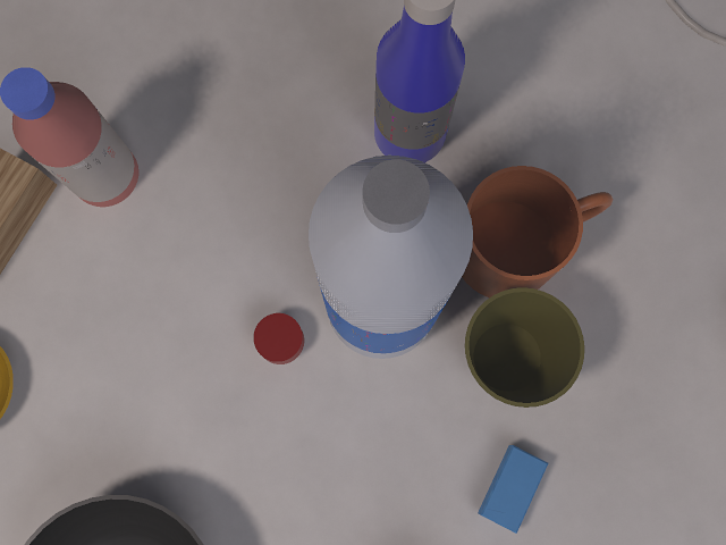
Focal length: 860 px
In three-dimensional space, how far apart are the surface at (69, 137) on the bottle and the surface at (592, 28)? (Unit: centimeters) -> That's roughly 43.8 cm.
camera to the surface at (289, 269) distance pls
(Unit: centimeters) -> 69.5 cm from the camera.
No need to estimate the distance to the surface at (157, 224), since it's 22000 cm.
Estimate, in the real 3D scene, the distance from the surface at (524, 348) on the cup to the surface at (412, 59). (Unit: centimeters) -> Estimated: 25.3 cm.
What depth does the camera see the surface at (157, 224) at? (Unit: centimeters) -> I think there's been a mix-up: it looks like 70.2 cm, not 22000 cm.
